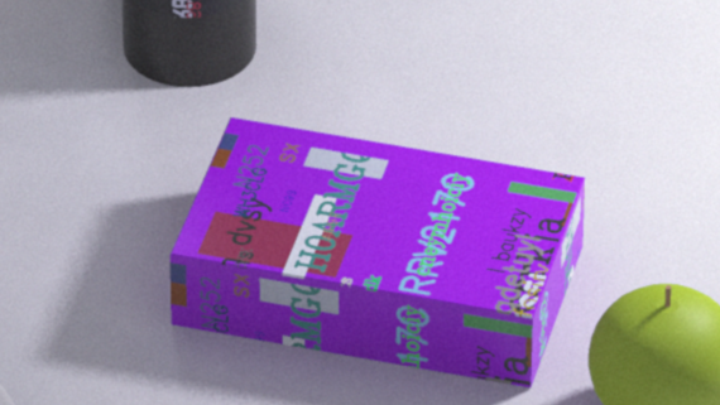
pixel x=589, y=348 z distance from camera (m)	2.78
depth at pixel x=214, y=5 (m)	2.94
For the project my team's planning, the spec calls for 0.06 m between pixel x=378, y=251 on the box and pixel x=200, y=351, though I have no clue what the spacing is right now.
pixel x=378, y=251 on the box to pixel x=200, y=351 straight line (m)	0.09
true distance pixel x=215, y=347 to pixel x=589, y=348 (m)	0.17
